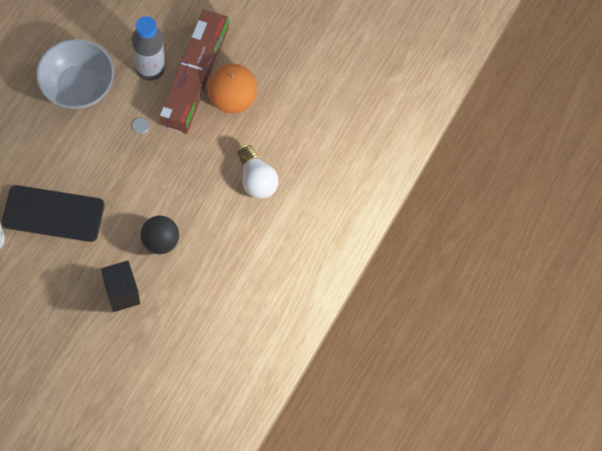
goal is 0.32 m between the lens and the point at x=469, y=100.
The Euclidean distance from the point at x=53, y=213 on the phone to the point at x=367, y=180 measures 0.47 m.
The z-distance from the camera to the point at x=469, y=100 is 3.27 m.
